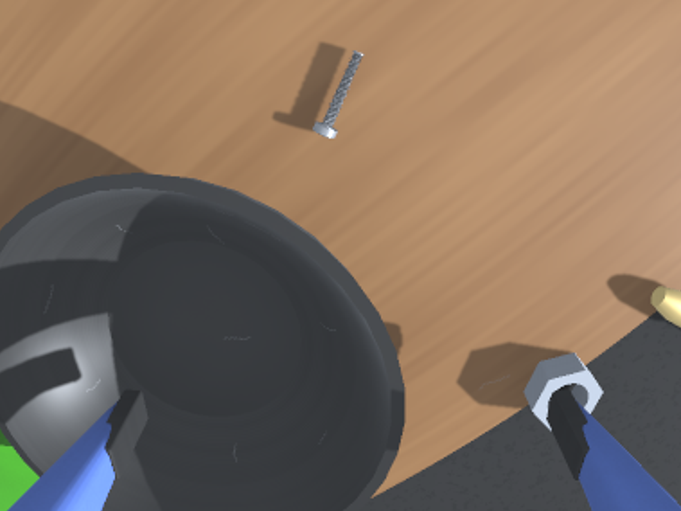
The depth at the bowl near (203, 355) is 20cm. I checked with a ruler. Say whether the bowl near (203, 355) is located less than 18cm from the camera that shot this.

no

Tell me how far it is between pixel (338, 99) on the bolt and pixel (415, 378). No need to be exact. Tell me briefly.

The direct distance between pixel (338, 99) on the bolt and pixel (415, 378) works out to 11cm.

